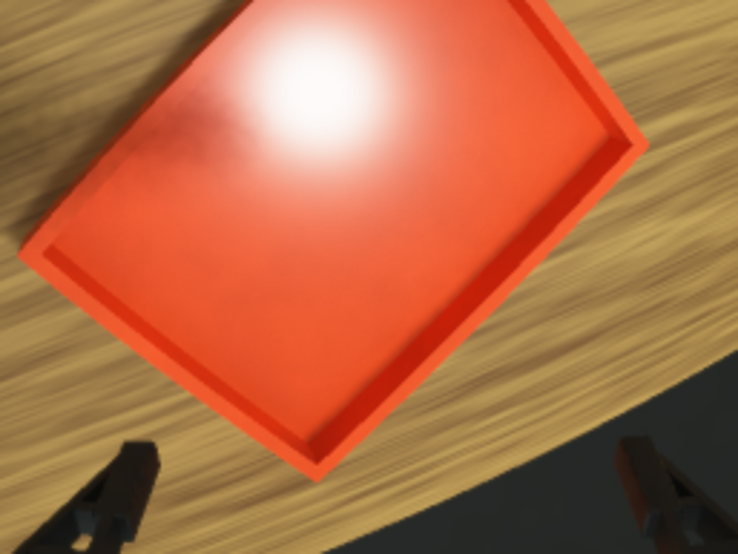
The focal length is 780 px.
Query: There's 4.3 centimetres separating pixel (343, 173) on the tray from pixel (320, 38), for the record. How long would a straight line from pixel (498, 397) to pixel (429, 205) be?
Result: 8.7 centimetres
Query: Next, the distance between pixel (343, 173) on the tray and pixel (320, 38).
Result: 4.3 centimetres
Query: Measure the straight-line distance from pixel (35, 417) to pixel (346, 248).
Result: 12 centimetres
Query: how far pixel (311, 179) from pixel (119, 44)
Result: 7.2 centimetres
